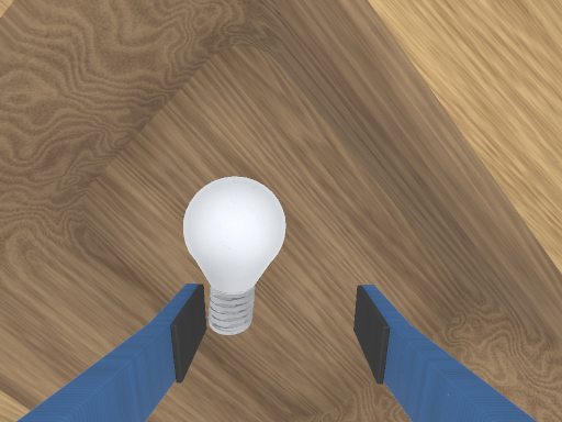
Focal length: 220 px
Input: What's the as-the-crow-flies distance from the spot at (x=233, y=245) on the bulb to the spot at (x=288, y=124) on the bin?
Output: 8.4 centimetres.
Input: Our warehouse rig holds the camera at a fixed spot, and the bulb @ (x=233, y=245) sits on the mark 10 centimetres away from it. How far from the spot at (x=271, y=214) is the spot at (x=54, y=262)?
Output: 12.9 centimetres.
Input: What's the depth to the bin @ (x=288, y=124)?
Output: 14.4 centimetres.
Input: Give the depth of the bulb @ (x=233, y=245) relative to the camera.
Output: 10 centimetres.
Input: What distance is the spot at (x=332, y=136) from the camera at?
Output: 14.6 centimetres.
